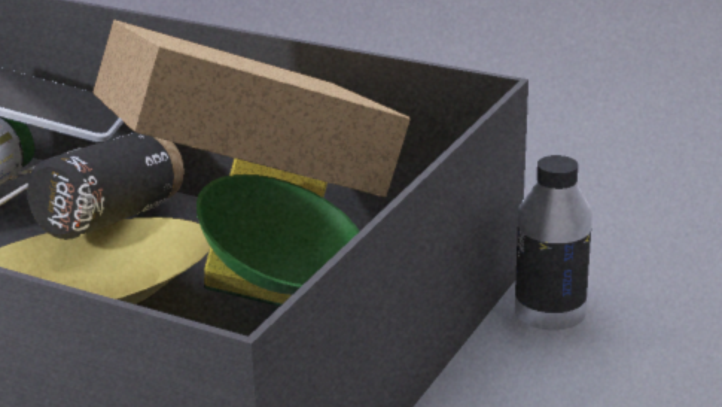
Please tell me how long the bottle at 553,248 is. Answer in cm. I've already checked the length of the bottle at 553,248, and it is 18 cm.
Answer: 18 cm
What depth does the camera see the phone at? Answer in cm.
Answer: 160 cm
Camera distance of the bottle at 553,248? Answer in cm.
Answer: 138 cm
